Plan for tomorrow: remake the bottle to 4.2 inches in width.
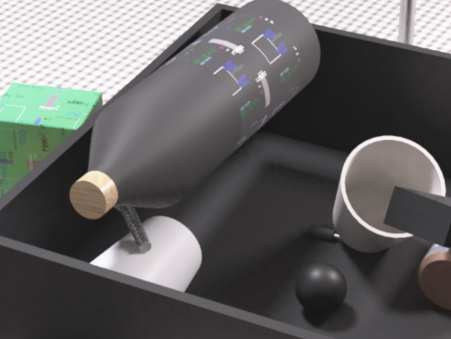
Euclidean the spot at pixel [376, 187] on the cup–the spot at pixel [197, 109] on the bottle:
8.1 inches
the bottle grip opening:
3.4 inches
